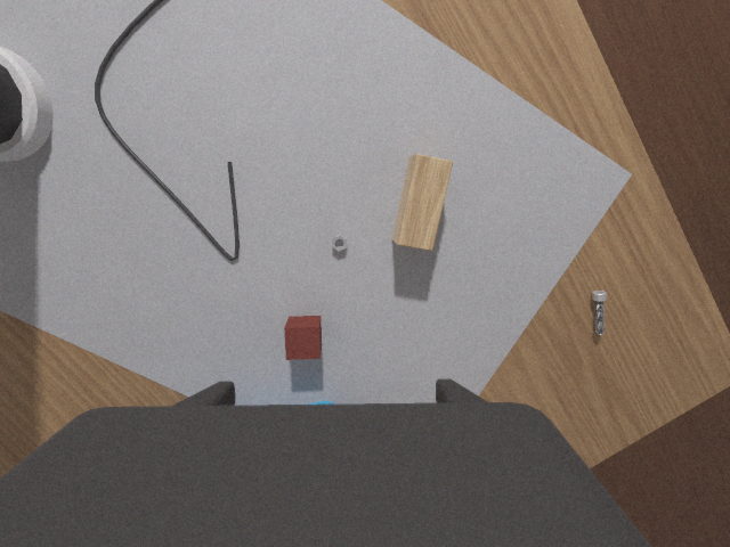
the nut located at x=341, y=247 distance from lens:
354 mm.
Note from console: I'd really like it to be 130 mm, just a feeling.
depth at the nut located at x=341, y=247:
354 mm.
